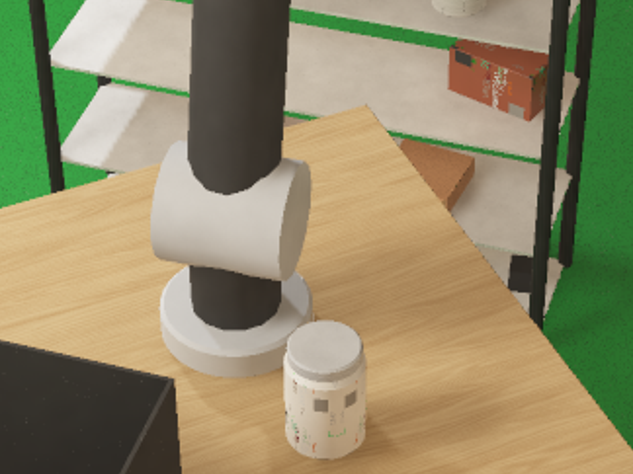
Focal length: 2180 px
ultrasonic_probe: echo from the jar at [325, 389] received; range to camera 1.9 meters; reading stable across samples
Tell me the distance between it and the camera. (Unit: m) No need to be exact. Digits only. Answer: 1.9
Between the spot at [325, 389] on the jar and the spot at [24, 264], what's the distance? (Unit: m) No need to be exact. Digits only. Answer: 0.4
